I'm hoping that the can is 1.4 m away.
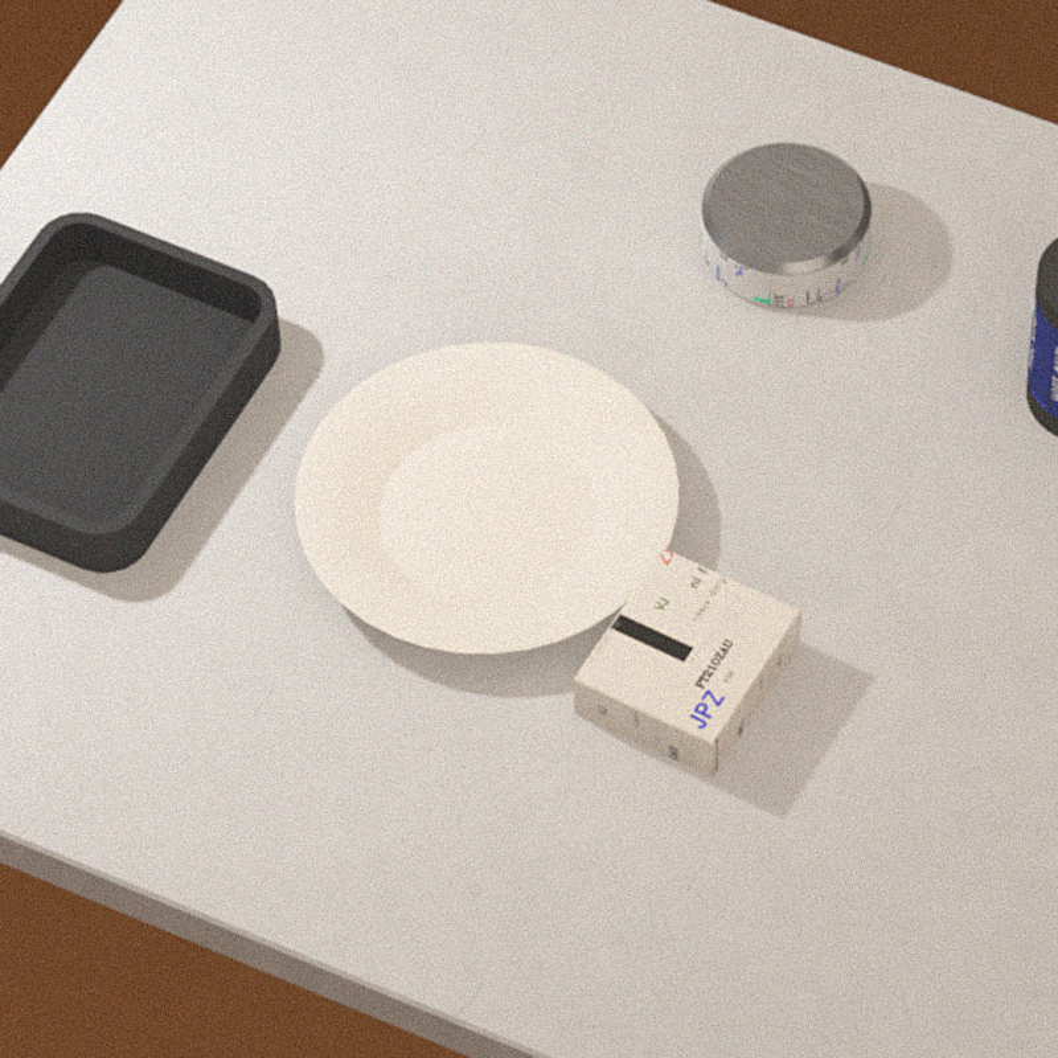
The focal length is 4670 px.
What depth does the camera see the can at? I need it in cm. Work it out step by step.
Actual size ≈ 8.4 cm
Edges: (701, 224), (870, 224)
Size in pixels = 870 - 701 = 169 px
Depth = focal length * actual size / size in pixels = 4670 * 8.4 / 169 = 232.1 cm
